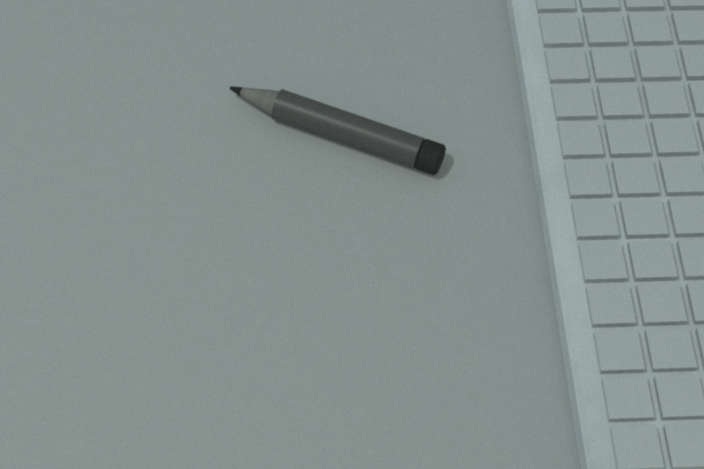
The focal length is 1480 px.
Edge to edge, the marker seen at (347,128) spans 13 millimetres.
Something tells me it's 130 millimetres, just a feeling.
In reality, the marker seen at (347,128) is 13 millimetres wide.
